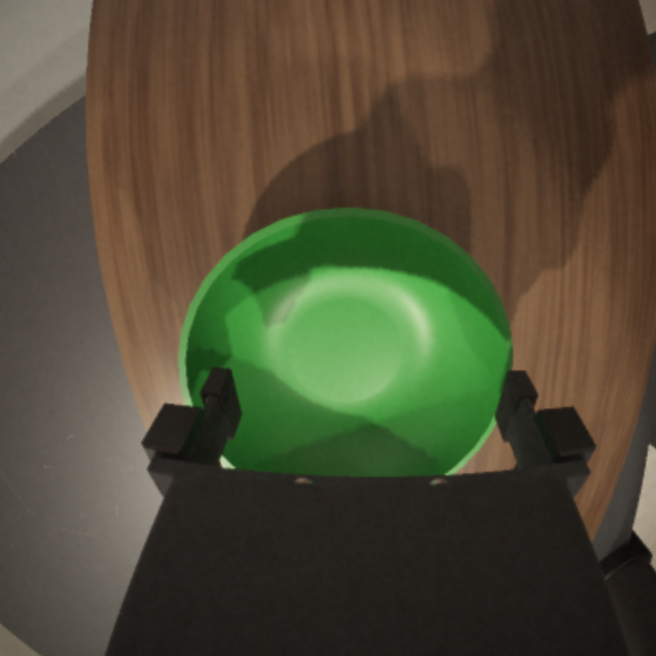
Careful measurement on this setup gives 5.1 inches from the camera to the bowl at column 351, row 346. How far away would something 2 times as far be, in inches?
10.2 inches
